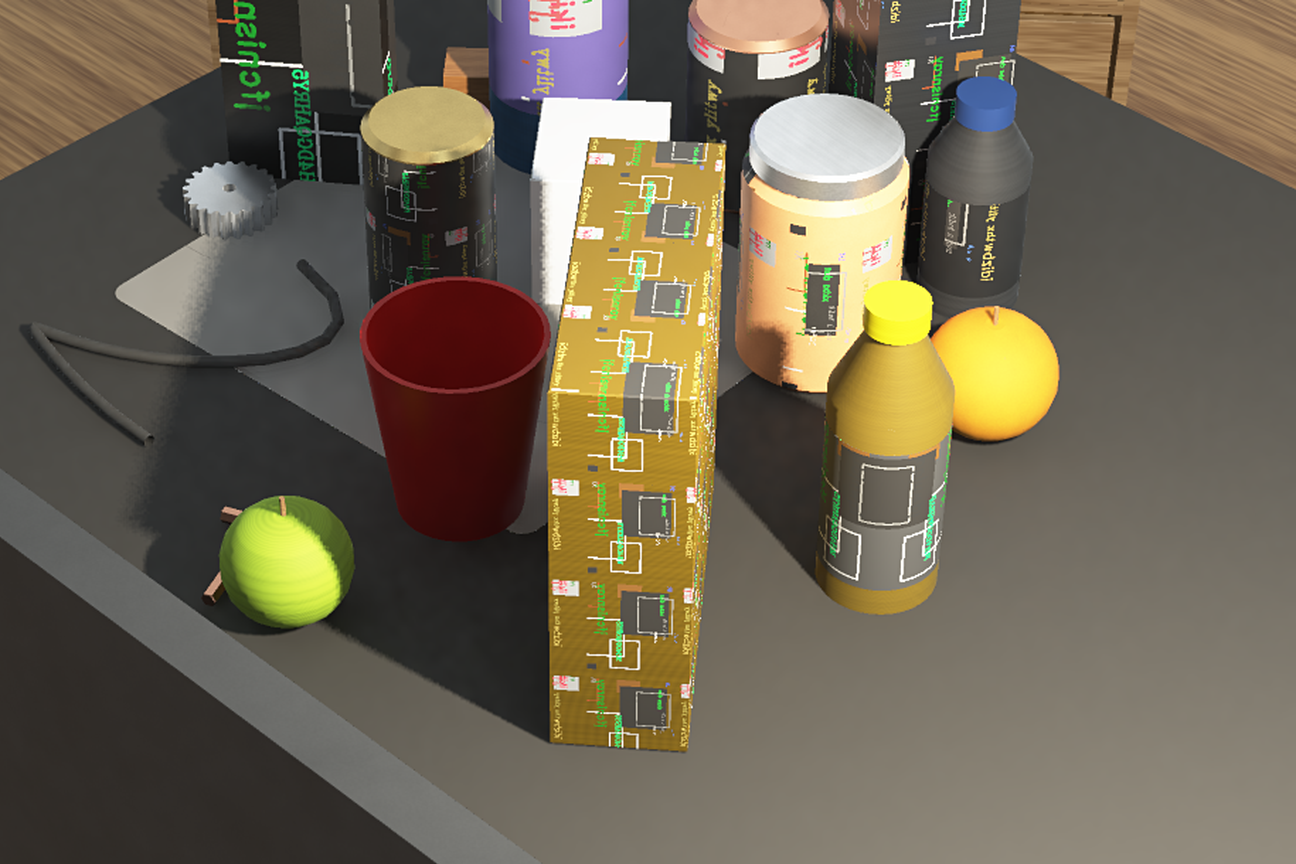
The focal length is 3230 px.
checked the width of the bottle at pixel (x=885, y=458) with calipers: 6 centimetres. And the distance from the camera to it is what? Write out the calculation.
True size = 6.0 cm, as given
Edges: (822, 442), (948, 452)
Size in pixels = √((948 − 822)² + (452 − 442)²) = 126 px
Distance from the camera = focal length × true size ÷ size in pixels = 3230 × 6.0 ÷ 126 = 153.8 cm
